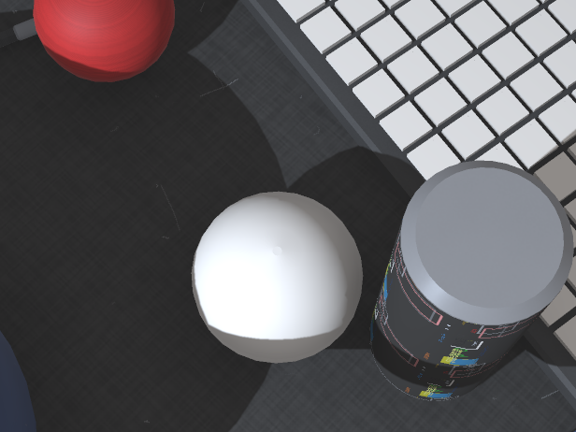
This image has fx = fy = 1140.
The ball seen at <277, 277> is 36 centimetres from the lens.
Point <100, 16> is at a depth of 40.4 centimetres.
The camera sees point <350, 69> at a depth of 43.2 centimetres.
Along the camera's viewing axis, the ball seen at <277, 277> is 36 centimetres out.
